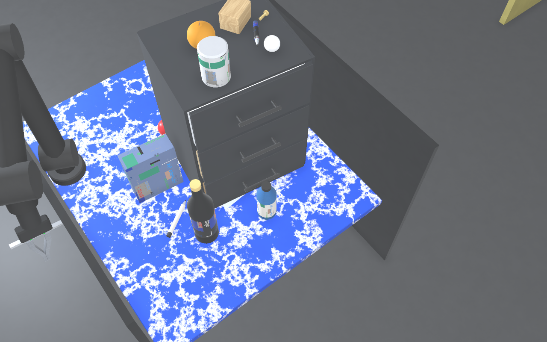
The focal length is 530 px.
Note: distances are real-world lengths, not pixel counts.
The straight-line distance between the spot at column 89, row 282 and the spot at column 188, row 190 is 0.93 meters.
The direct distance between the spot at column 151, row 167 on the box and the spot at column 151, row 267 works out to 0.3 meters.
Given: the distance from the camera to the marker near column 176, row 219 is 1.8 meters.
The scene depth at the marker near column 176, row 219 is 1.8 meters.
